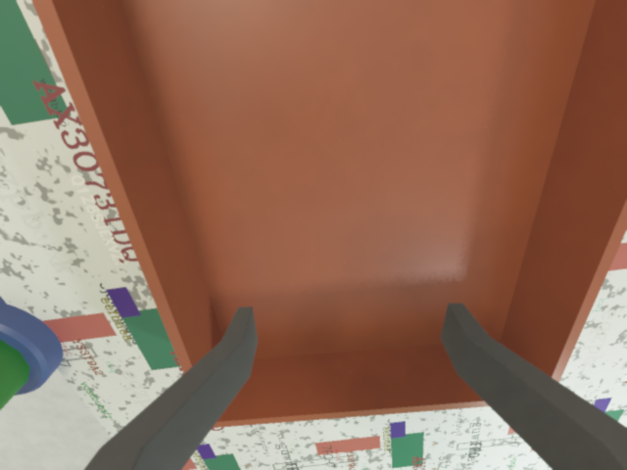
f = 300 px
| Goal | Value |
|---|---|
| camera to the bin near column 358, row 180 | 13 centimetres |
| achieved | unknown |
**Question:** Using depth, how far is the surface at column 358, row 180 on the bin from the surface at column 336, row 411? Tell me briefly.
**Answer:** 17 centimetres or so.

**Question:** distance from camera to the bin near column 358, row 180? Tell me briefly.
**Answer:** 20 centimetres or so.

